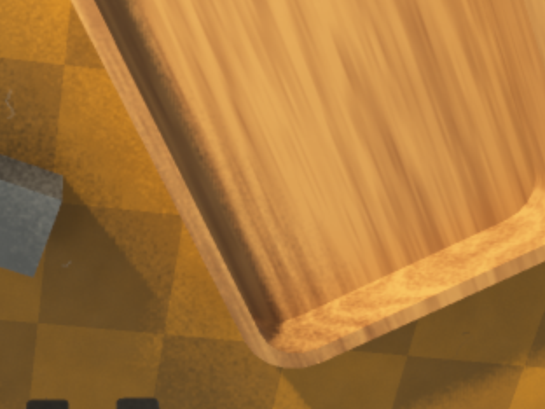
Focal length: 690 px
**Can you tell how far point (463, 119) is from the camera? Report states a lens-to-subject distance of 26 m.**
It looks closer to 25.8 centimeters, so I'd double-check that 26 m.

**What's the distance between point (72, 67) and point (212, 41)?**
4.6 centimeters.

